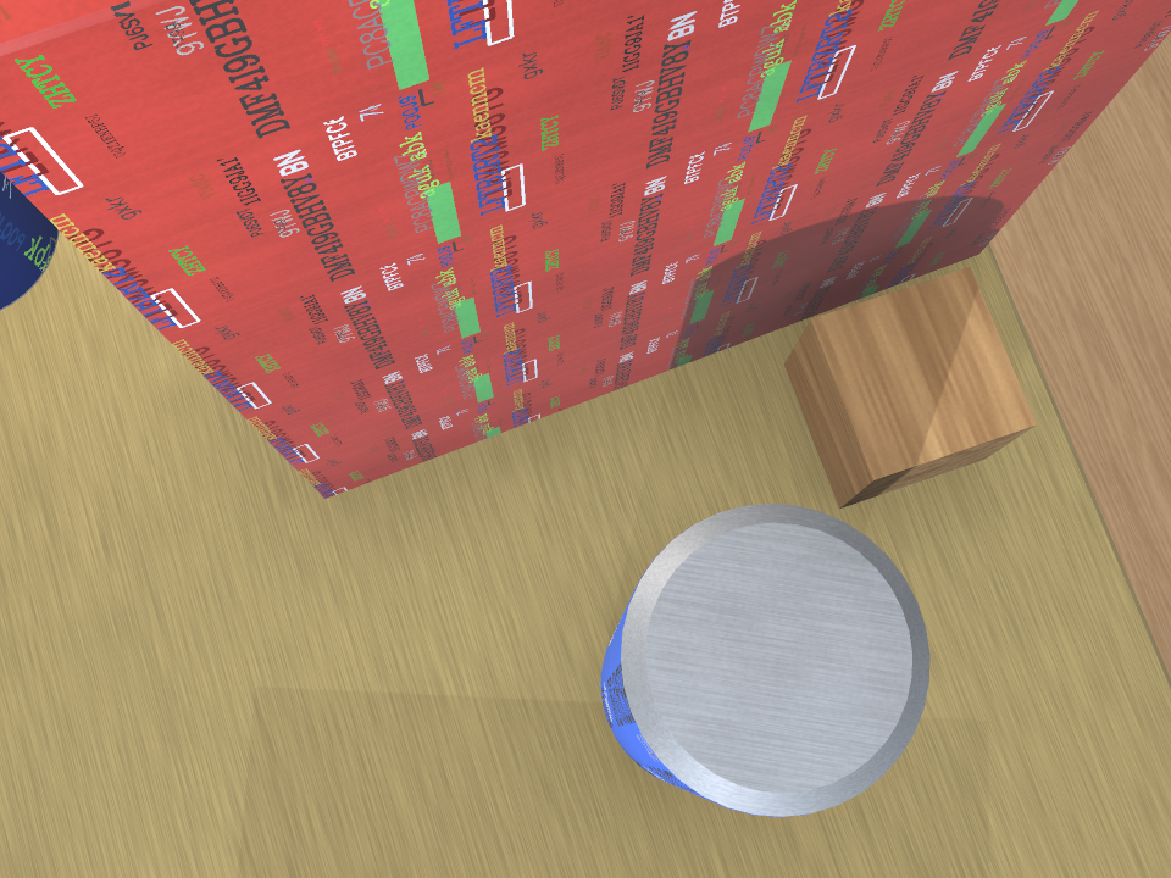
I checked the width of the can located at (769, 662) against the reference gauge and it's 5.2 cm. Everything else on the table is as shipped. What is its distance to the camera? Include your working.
True size = 5.2 cm (as stated)
Endpoints: (631, 598), (918, 721)
Size in pixels = √((918 − 631)² + (721 − 598)²) = 312 px
Focal length ≈ 1390 px
Distance from the camera = focal length × true size ÷ size in pixels = 1390 × 5.2 ÷ 312 = 23.2 cm
